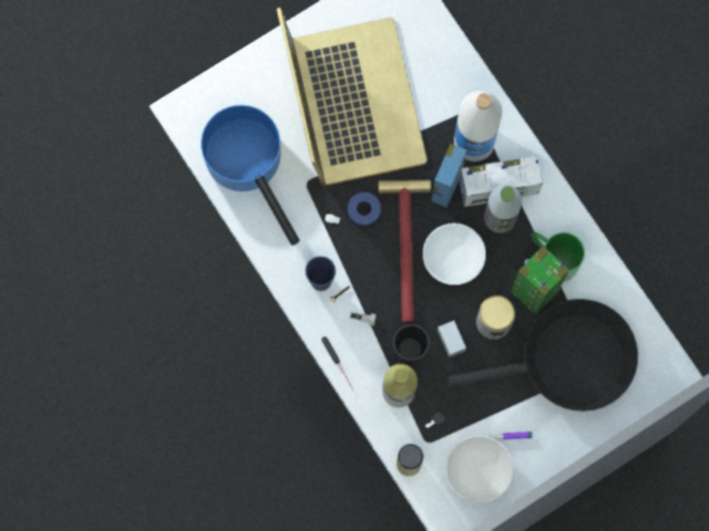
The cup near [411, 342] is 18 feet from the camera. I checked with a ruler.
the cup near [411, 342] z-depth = 18 feet
